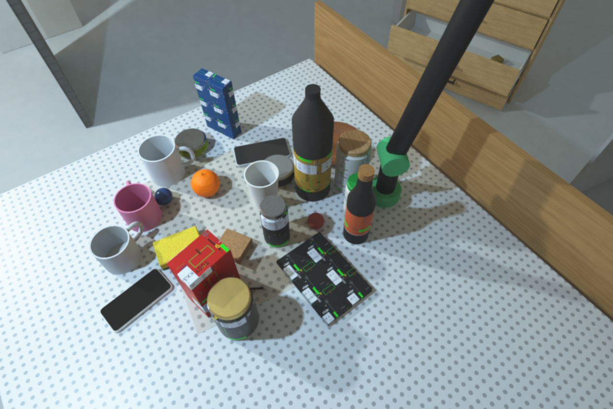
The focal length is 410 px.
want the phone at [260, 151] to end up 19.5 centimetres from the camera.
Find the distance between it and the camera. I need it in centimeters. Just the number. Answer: 109.3
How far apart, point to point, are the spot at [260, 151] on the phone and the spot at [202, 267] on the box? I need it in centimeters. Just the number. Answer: 44.9
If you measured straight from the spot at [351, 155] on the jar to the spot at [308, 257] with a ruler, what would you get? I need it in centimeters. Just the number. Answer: 24.6
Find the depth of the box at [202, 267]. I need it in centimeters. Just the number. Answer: 73
